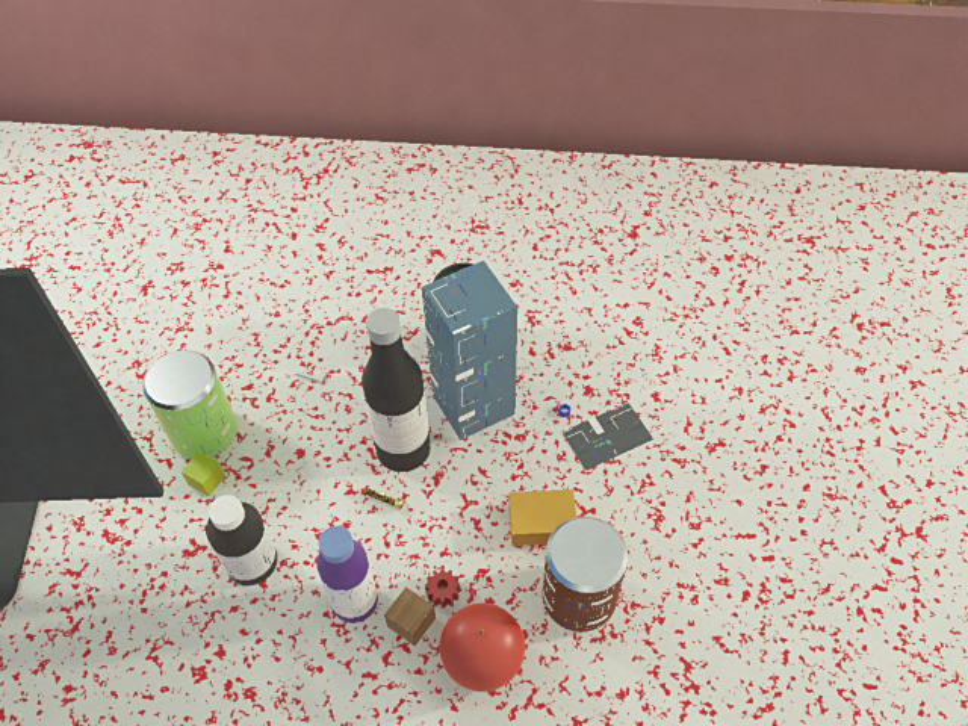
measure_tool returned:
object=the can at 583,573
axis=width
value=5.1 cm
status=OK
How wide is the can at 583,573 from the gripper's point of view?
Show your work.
Physical span ≈ 5.1 cm, as given
There's nothing to calculate: the width is 5.1 cm.
